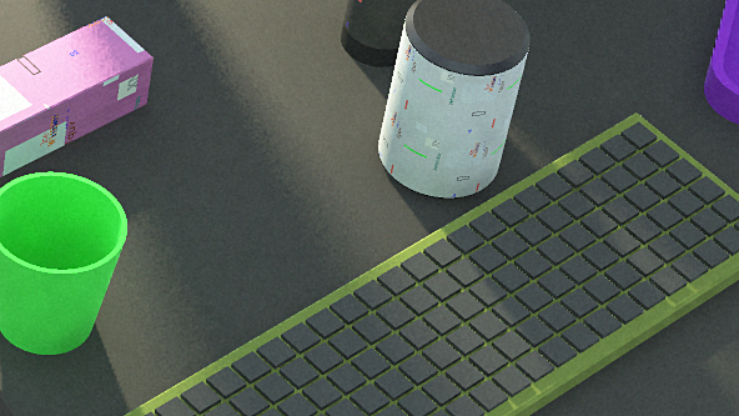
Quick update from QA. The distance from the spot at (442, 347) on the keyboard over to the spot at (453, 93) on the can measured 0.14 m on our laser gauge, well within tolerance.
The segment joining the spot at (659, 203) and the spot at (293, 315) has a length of 0.23 m.
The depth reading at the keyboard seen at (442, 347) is 1.79 m.
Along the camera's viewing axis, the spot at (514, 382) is 1.78 m out.
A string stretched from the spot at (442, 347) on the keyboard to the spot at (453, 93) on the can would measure 0.14 m.
